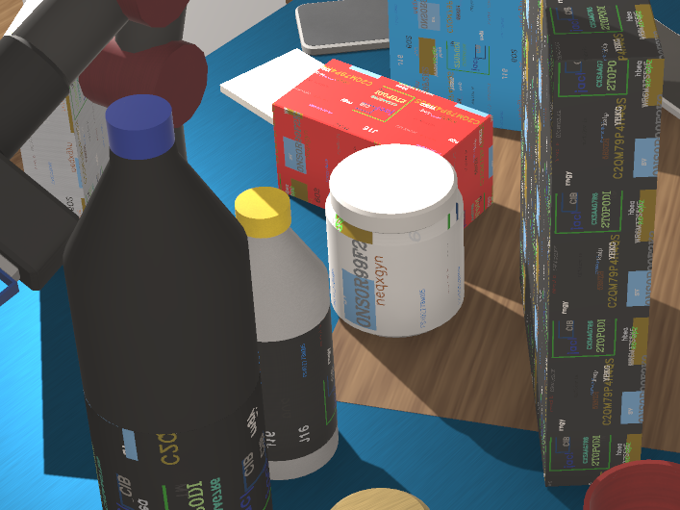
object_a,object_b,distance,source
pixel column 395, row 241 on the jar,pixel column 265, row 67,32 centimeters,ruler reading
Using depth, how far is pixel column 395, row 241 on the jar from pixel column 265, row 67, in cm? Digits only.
32
